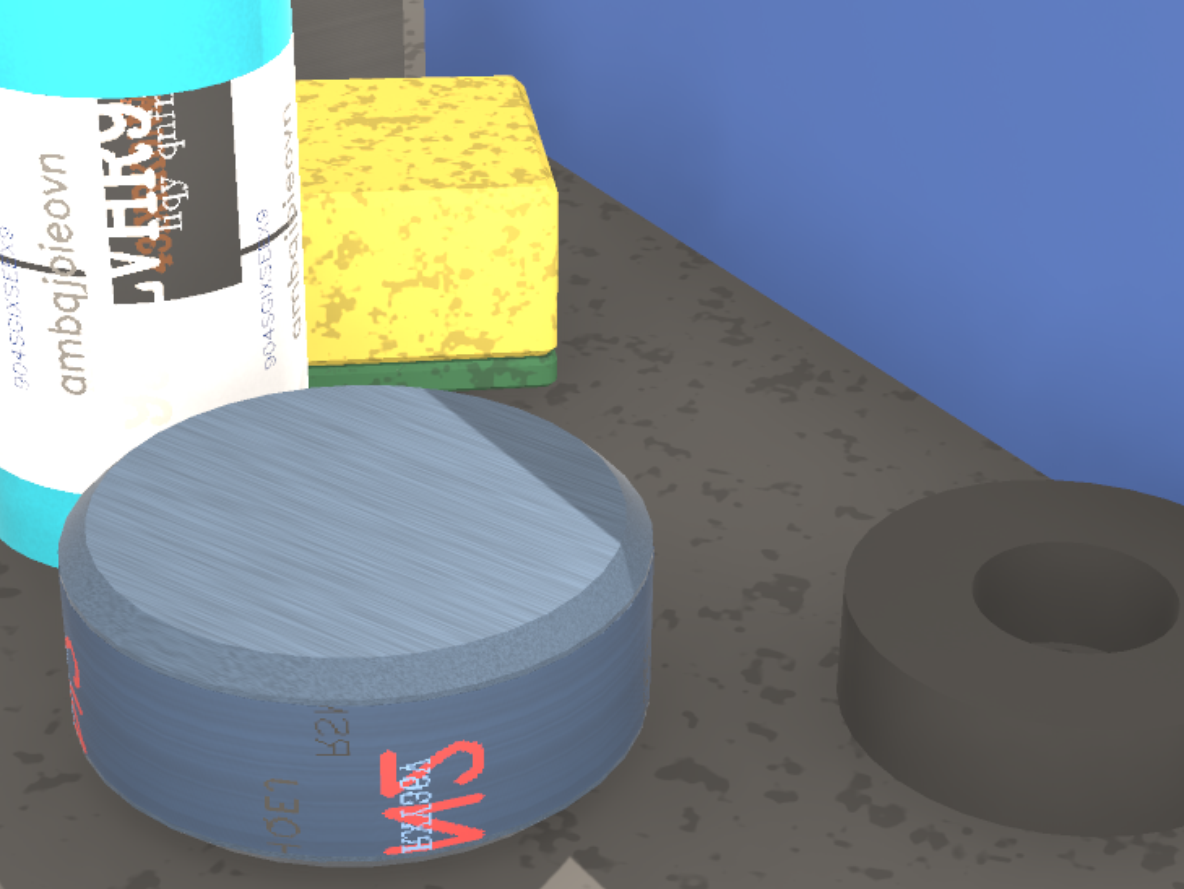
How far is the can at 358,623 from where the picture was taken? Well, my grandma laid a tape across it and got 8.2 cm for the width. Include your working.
Real size = 8.2 cm (as stated)
Edges: (64, 625), (650, 625)
Size in the image = 650 - 64 = 586 px
Focal length ~ 2760 px
Depth = focal length * real size / size in the image = 2760 * 8.2 / 586 = 38.6 cm
